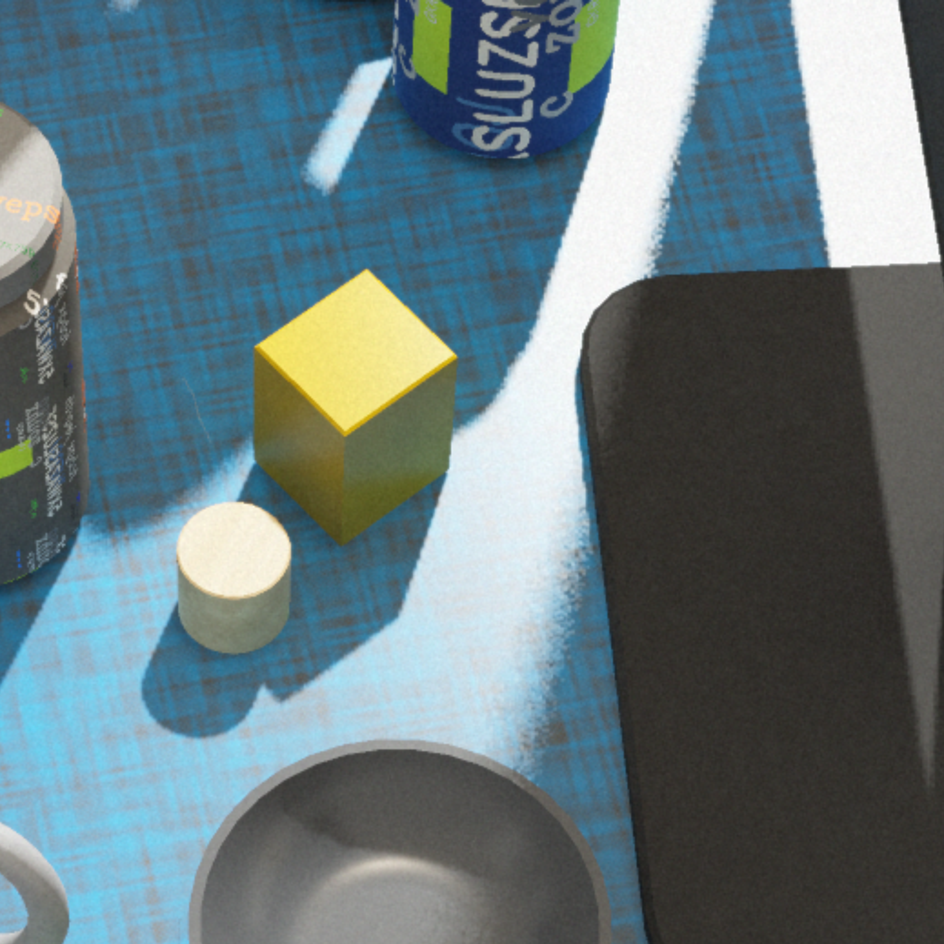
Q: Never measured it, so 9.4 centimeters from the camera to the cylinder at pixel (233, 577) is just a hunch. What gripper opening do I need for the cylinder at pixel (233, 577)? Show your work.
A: Distance from the camera ≈ 114.2 cm
Endpoints: (177, 577), (288, 577)
Span in the image = 288 - 177 = 111 px
Focal length ≈ 4500 px
Physical span = distance from the camera × span in the image / focal length = 114.2 × 111 / 4500 = 2.8 cm
